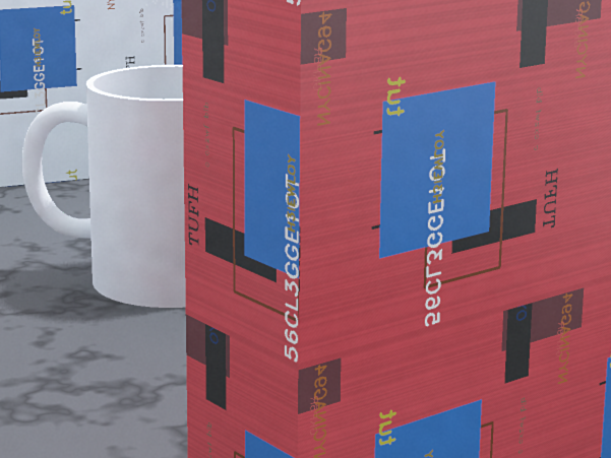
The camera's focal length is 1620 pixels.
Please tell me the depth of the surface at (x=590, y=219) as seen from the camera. 53 cm
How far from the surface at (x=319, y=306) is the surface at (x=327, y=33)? 7.9 cm
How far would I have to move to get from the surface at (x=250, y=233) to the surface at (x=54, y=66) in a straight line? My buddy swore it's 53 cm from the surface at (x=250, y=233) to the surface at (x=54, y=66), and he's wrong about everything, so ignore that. 49.9 cm
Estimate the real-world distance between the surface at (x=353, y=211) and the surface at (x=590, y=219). 10.3 cm
